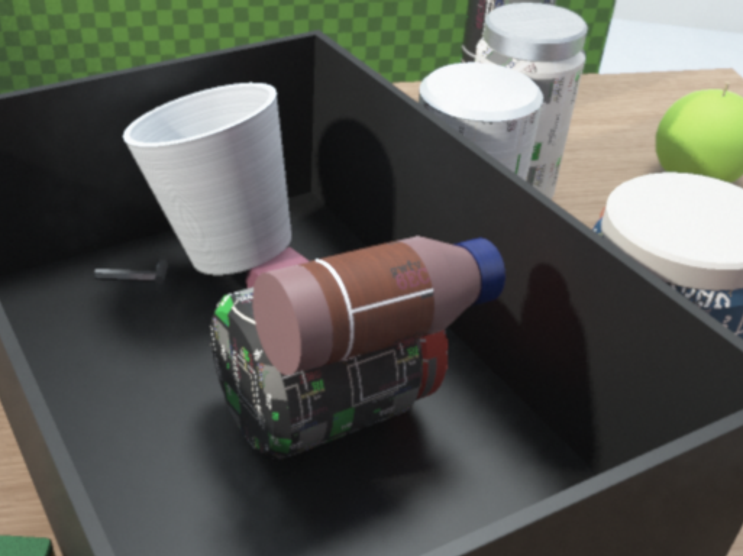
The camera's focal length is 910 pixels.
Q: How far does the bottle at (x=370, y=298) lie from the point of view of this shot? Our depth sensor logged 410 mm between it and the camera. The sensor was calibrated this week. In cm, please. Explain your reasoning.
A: Depth = 41.0 cm (from the question)
No estimate is needed, so the answer is 41.0 cm.
